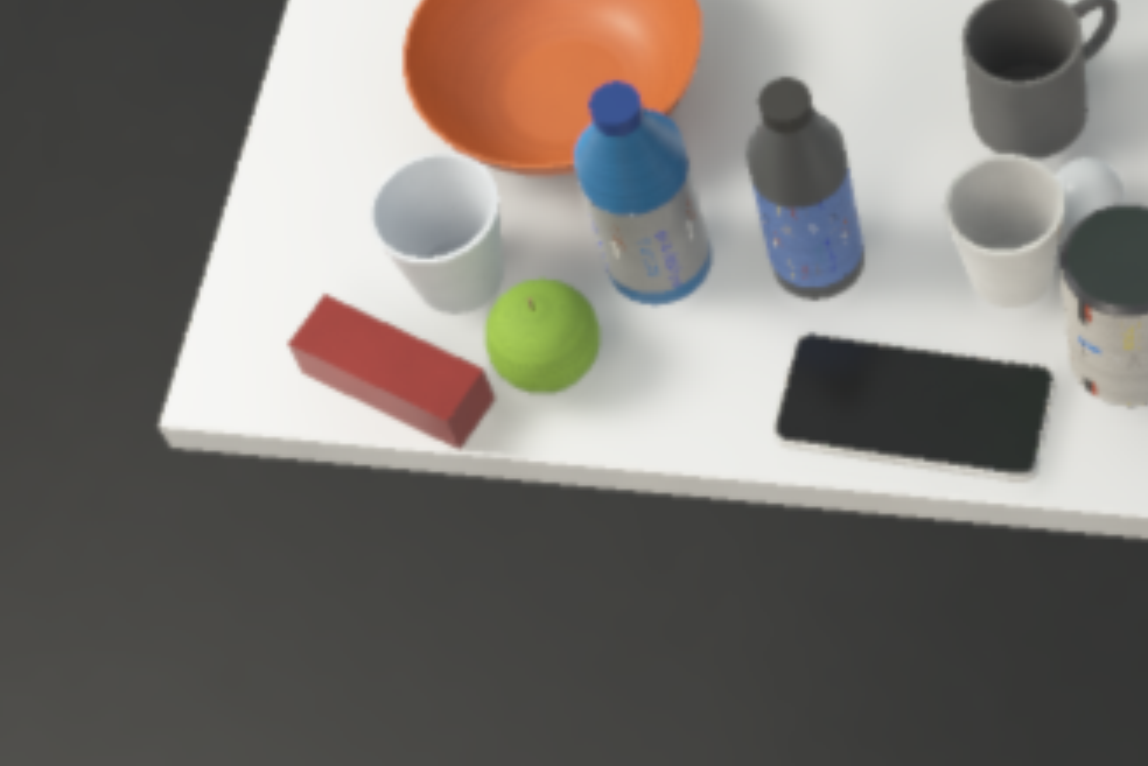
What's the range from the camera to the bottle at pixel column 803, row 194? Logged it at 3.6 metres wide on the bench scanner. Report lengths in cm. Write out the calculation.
3.6 metres can't be right, so I'll go by the picture.
Physical span ≈ 5.2 cm
Opposite edges: (758, 198), (847, 178)
Span in the image = sqrt((847 - 758)^2 + (198 - 178)^2) = 91 px
Focal length ≈ 3120 px
Depth = focal length * physical span / span in the image = 3120 * 5.2 / 91 = 178.3 cm
